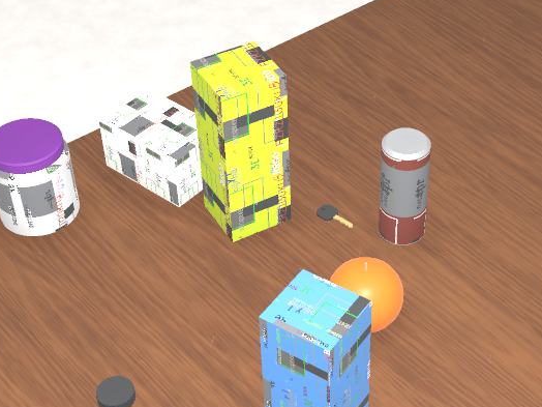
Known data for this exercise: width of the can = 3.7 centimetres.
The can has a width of 3.7 centimetres.
